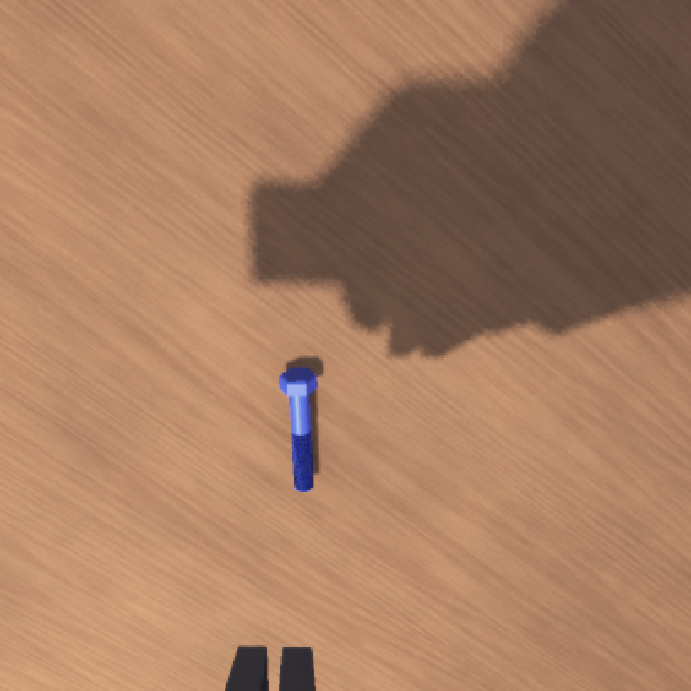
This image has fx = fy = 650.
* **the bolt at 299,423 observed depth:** 7.4 inches
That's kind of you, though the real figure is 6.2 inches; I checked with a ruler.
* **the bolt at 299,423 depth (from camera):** 6.2 inches
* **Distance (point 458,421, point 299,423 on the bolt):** 1.6 inches
